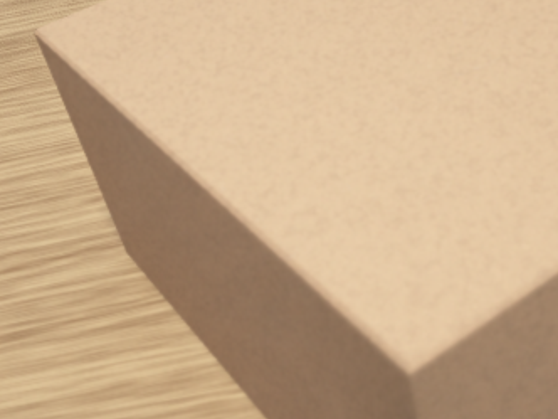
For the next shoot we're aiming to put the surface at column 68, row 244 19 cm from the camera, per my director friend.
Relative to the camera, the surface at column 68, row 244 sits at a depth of 26.3 cm.
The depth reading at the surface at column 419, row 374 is 10.6 cm.
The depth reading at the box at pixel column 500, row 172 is 13.1 cm.
